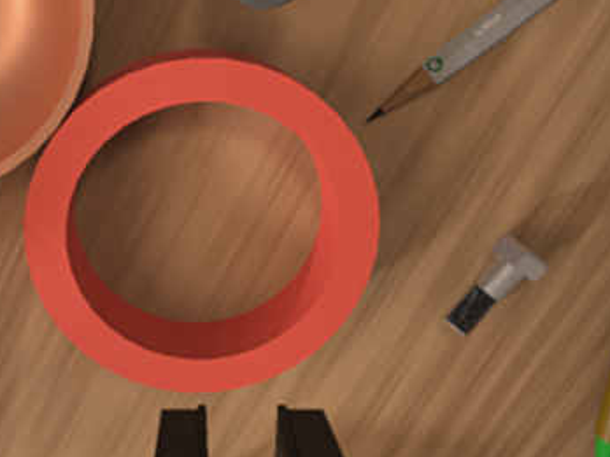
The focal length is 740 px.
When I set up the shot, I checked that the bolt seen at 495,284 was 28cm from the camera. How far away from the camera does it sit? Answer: 28cm
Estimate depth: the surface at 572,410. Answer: 32cm
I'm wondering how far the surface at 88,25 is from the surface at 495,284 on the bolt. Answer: 17cm
